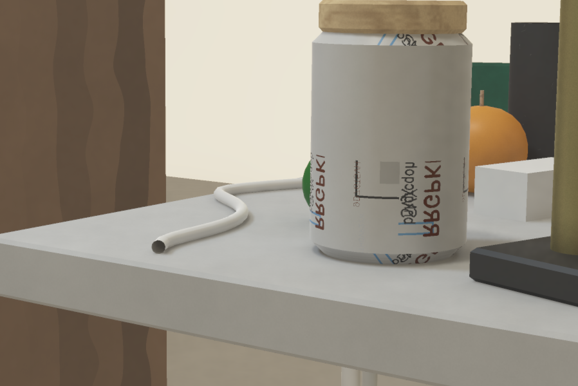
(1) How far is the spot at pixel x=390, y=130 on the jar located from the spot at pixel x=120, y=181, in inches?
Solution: 26.7
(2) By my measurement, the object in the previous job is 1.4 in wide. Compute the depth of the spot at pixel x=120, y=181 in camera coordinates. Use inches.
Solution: 47.7
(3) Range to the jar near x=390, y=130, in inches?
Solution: 22.2
